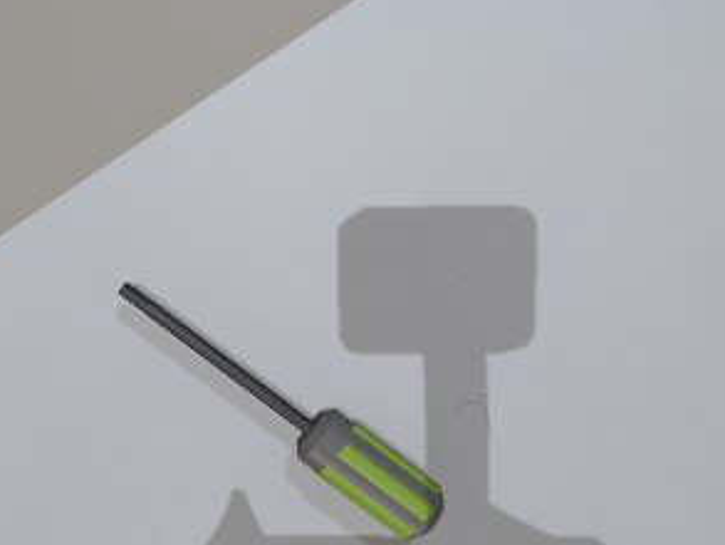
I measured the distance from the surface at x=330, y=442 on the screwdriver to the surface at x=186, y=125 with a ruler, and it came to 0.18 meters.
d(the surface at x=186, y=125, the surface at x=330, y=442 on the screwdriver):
0.18 meters
